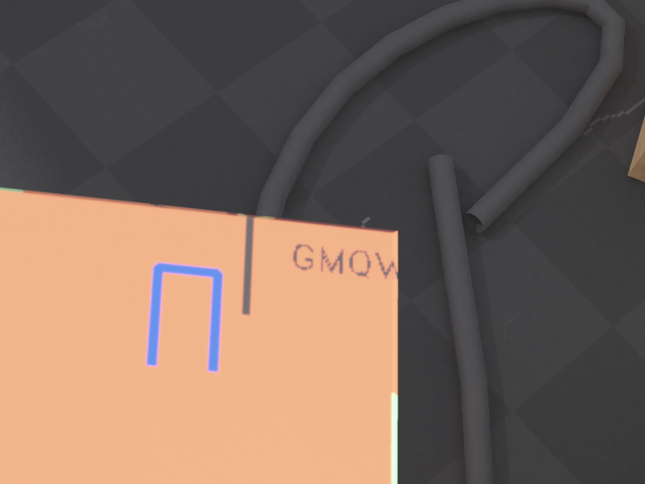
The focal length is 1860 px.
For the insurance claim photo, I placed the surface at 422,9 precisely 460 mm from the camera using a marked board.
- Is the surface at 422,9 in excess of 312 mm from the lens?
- yes
